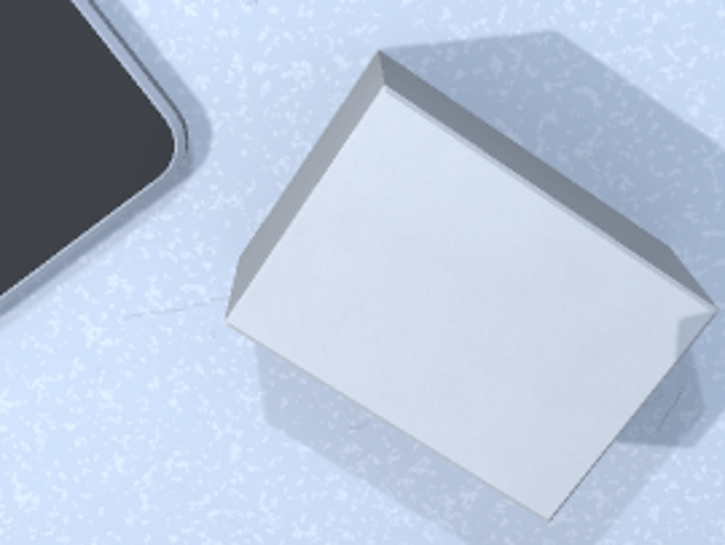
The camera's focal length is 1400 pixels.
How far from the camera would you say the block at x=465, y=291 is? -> 249 millimetres
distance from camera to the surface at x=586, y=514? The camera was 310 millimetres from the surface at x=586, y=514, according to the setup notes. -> 310 millimetres
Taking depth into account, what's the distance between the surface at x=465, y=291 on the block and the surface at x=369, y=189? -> 25 millimetres
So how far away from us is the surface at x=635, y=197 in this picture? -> 289 millimetres
